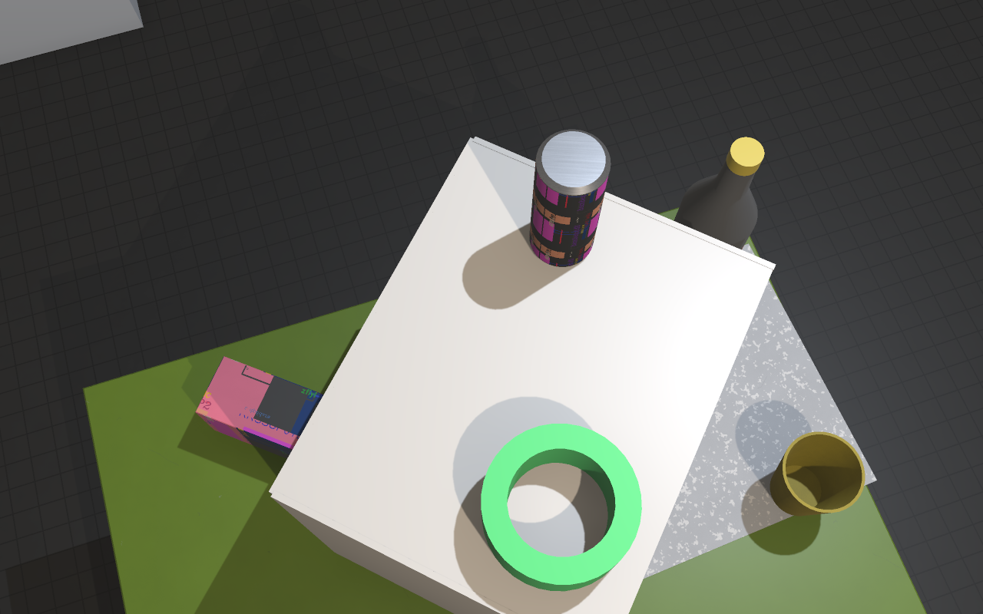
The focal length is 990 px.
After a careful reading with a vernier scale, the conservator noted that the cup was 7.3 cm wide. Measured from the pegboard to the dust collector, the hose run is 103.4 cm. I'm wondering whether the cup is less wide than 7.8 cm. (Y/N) Y
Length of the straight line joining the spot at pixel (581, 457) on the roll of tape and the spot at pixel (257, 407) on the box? It comes to 35.5 cm.
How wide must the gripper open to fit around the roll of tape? 9.2 cm
